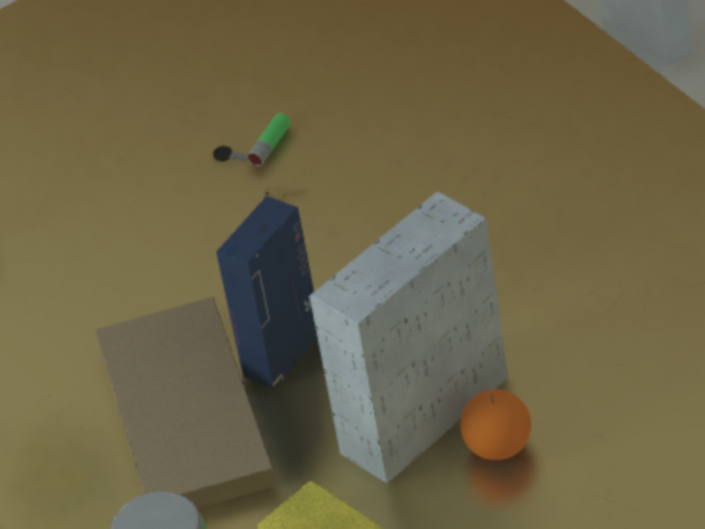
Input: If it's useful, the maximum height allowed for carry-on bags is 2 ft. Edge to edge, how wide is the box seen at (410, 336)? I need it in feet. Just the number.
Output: 0.6
